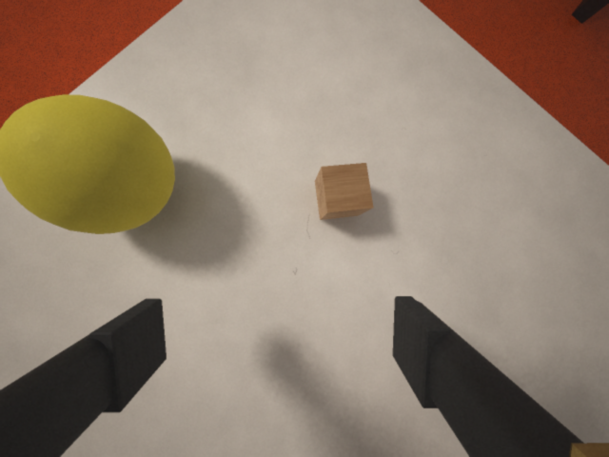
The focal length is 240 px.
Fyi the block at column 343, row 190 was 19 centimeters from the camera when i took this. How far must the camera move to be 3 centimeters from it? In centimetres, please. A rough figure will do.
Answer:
16 centimeters
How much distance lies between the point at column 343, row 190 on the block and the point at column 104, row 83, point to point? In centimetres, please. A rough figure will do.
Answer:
24 centimeters
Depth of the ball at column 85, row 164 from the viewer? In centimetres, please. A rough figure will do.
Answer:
13 centimeters
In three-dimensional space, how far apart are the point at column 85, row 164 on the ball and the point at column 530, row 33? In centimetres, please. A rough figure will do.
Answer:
281 centimeters
